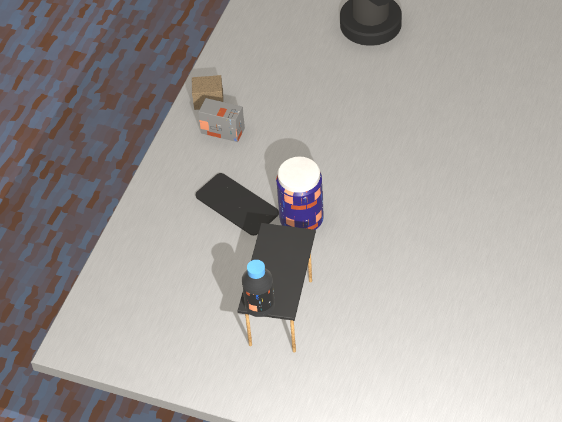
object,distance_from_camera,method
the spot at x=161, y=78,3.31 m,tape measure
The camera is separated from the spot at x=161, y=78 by 3.31 m.
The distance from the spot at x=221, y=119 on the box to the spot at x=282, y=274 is 0.39 m.
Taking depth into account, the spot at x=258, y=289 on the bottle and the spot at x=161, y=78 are 1.38 m apart.
